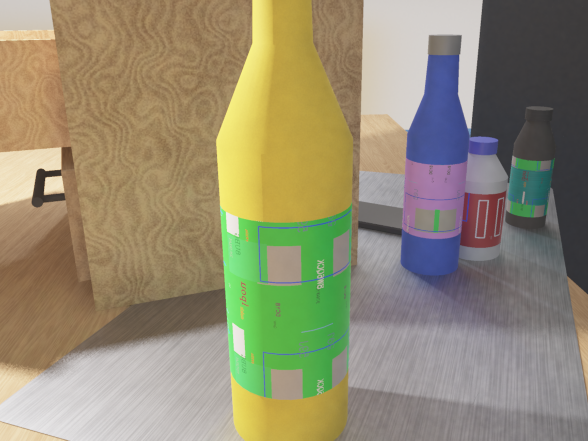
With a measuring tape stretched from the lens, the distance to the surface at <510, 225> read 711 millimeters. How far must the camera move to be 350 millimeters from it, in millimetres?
361 millimeters

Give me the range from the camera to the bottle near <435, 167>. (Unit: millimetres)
542 millimeters

